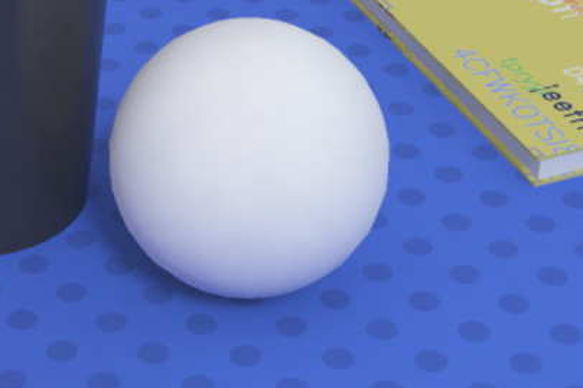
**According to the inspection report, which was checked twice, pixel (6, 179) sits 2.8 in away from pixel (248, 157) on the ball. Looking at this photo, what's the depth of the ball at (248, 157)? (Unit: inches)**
It's 14 in away.

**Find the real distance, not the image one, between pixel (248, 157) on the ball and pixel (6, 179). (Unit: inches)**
I'll go with the given 2.8 in.

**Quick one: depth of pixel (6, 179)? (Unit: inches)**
15.5 in from the camera.

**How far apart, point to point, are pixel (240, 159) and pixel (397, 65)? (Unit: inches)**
Straight line: 5.7 in.

